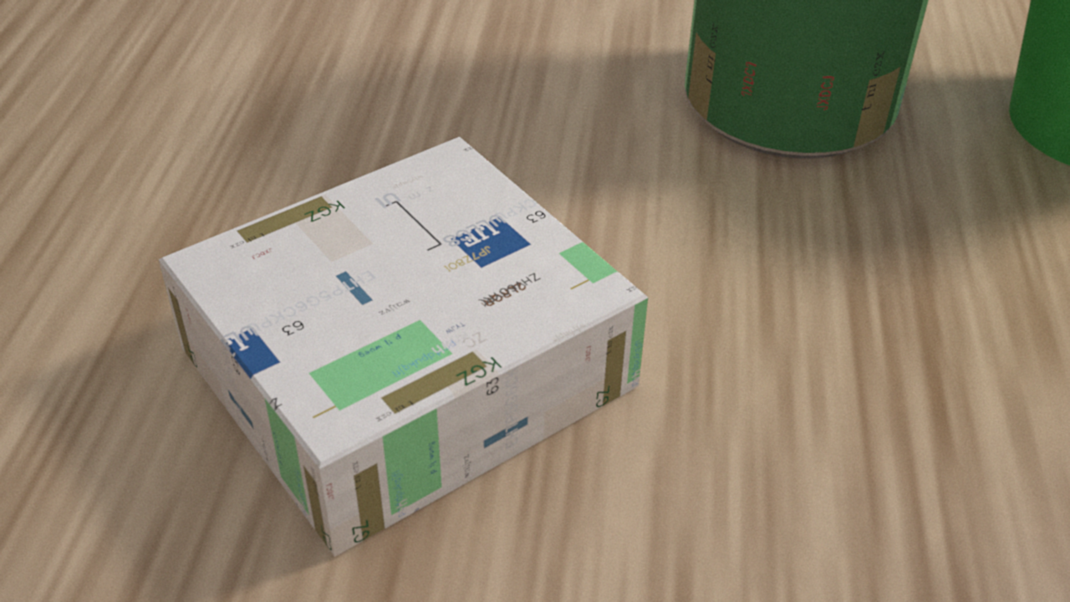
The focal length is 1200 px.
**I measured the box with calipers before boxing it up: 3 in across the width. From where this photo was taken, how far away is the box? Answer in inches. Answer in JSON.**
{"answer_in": 9}

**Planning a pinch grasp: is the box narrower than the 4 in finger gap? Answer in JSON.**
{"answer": true}

